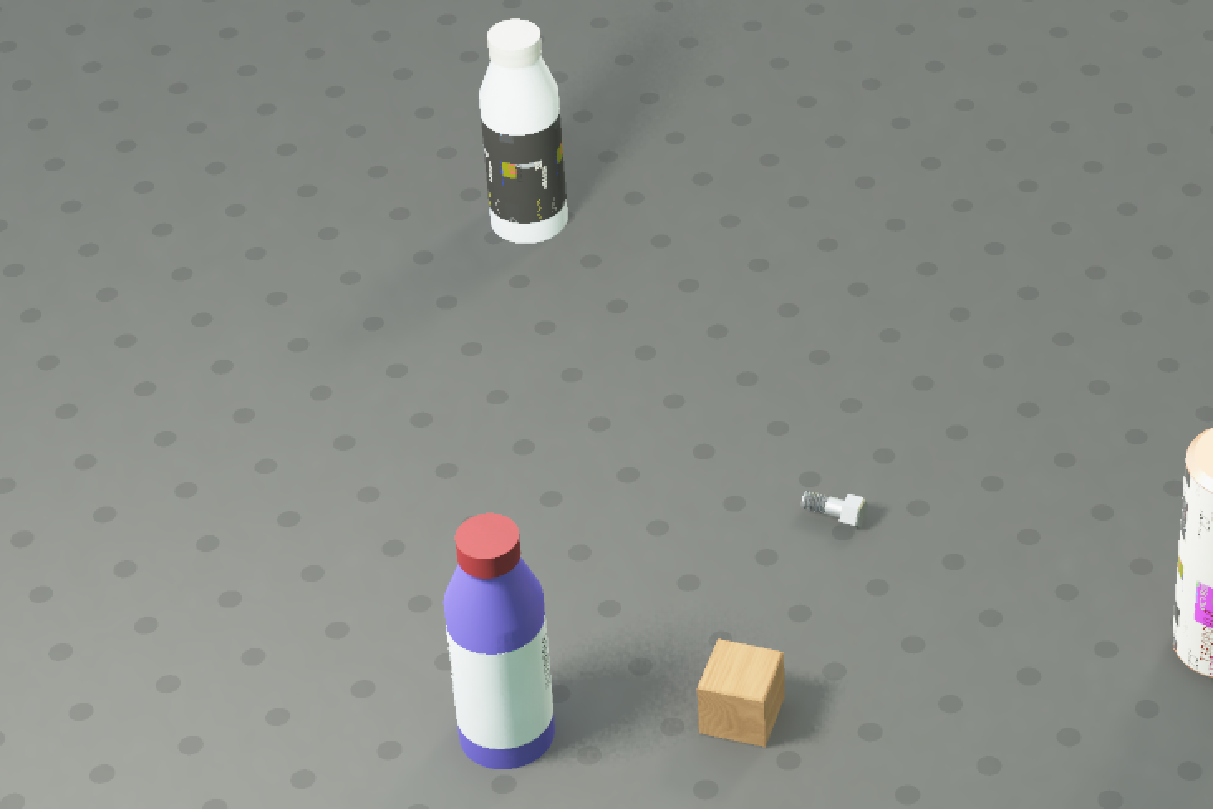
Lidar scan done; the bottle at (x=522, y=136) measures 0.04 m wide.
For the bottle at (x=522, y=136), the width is 0.04 m.
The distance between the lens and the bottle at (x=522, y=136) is 1.63 m.
